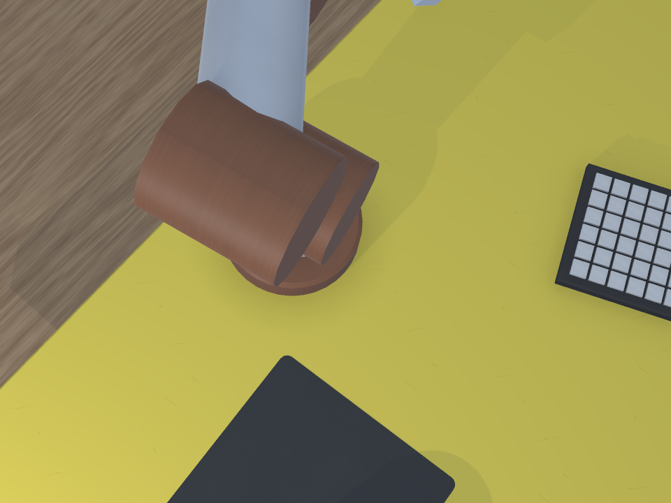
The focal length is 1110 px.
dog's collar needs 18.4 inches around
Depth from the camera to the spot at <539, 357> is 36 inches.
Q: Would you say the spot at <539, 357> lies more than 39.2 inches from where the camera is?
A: No
